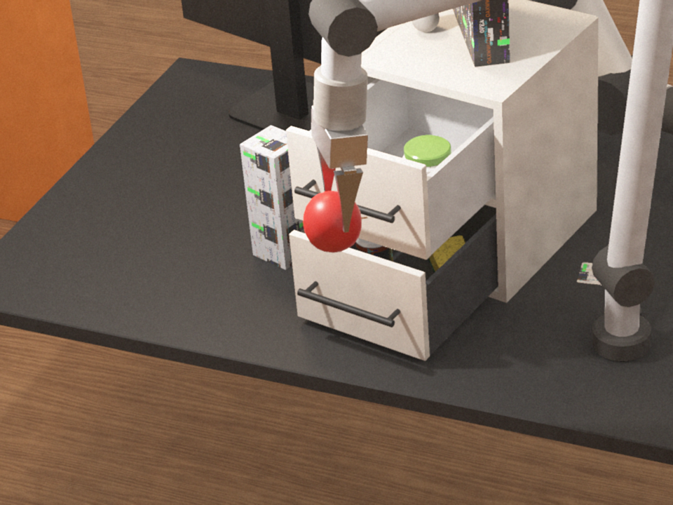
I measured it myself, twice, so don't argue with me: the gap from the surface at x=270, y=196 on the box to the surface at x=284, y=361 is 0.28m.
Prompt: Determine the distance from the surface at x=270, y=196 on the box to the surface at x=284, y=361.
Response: 0.28m

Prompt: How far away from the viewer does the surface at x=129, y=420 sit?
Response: 3.68m

